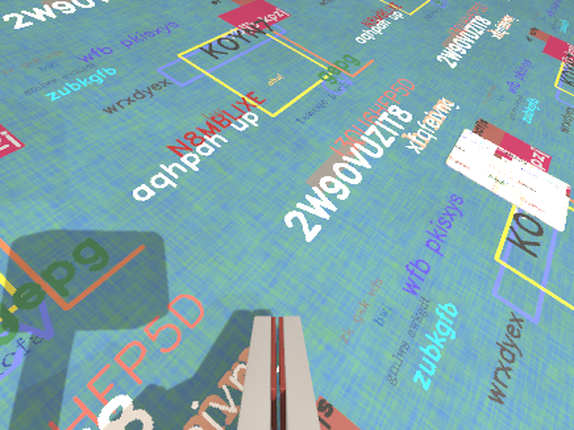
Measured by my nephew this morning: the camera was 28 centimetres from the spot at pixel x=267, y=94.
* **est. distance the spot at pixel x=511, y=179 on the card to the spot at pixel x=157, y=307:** 29 centimetres
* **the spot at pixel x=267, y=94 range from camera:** 28 centimetres
